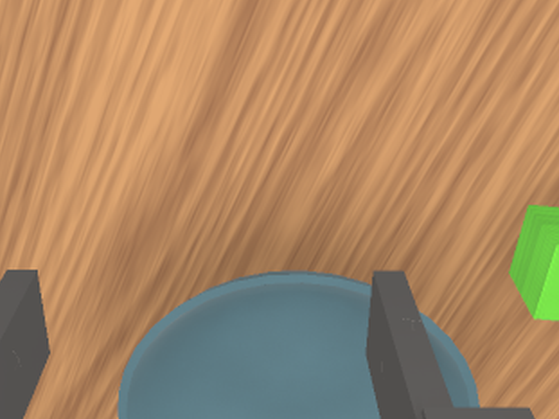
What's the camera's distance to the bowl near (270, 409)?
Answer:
Approx. 258 mm.
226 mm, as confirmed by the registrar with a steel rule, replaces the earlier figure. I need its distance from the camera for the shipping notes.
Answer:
226 mm.
